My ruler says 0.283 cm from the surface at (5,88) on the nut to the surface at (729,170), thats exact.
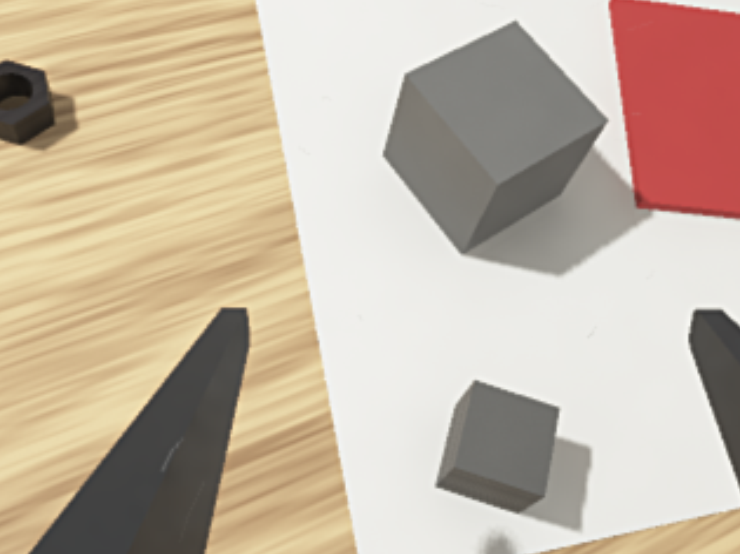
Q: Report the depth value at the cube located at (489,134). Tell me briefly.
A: Looks like 0.273 m.
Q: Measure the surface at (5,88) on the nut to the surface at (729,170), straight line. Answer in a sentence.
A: I think there's been a mix-up: it looks like 0.283 m, not 0.283 cm.
